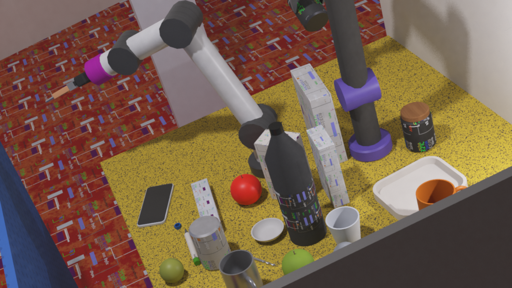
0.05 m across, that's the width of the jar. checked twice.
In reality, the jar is 0.05 m wide.
